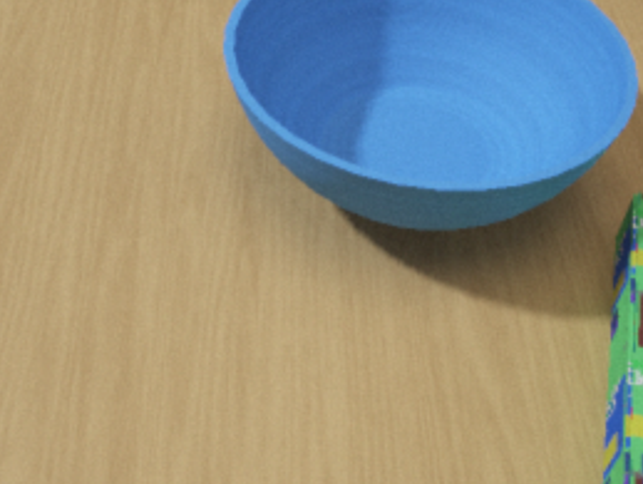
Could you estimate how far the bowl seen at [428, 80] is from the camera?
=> I'd estimate 12.3 inches.
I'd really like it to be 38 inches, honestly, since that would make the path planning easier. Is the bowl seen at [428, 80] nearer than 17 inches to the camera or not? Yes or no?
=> Yes.
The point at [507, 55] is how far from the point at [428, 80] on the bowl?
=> Around 1.2 inches, point to point.
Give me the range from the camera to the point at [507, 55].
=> About 12 inches.
